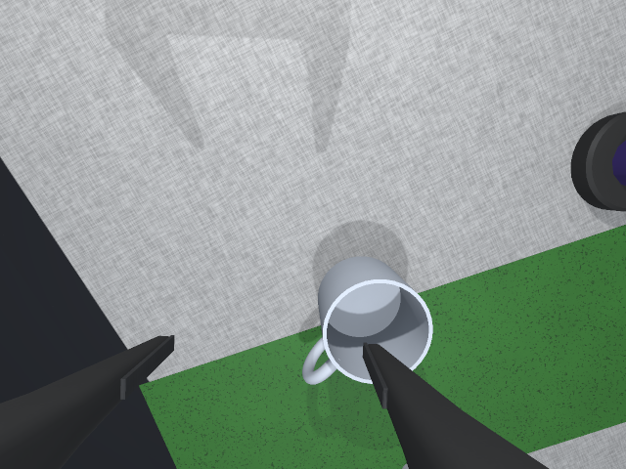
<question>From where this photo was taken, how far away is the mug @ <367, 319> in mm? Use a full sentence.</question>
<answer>Relative to the camera, the mug @ <367, 319> sits at a depth of 334mm.</answer>
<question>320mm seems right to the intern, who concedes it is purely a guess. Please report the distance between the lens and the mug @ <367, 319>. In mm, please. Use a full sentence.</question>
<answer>The depth of the mug @ <367, 319> is 334mm.</answer>
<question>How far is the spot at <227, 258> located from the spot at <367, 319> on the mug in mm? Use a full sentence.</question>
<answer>The distance from the spot at <367, 319> on the mug to the spot at <227, 258> is 148mm.</answer>
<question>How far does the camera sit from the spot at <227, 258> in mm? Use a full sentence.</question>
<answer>The camera sees the spot at <227, 258> at a depth of 325mm.</answer>
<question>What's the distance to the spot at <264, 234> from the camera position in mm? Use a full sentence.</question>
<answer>Measured from the camera, the spot at <264, 234> is 322mm away.</answer>
